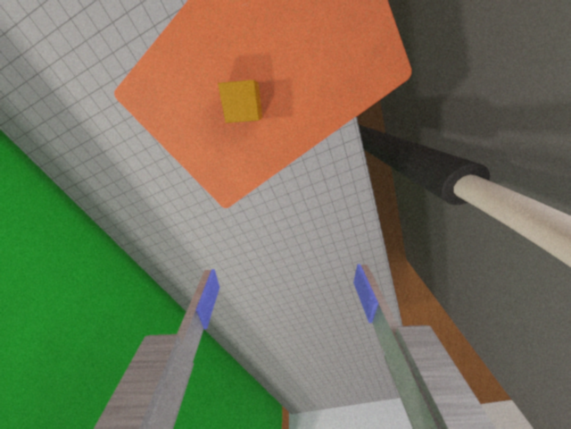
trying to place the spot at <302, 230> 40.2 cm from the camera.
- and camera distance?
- The spot at <302, 230> sits about 48.8 cm away.
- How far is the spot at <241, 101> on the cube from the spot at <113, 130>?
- That's roughly 26.9 cm.
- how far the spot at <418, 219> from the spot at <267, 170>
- It comes to 101.5 cm.
